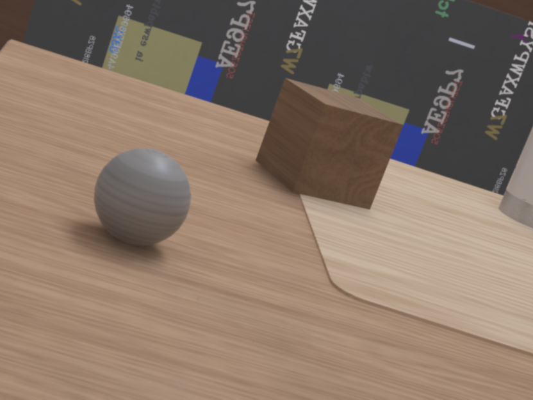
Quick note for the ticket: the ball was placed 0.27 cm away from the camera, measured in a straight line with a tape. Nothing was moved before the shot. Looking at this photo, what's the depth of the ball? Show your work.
0.27 cm can't be right, so I'll go by the picture.
Real size: about 3.8 cm
Edges: (94, 196), (190, 196)
Apparent size = 190 - 94 = 96 px
Focal length: about 1060 px
Depth = focal length * real size / apparent size = 1060 * 3.8 / 96 = 42.0 cm
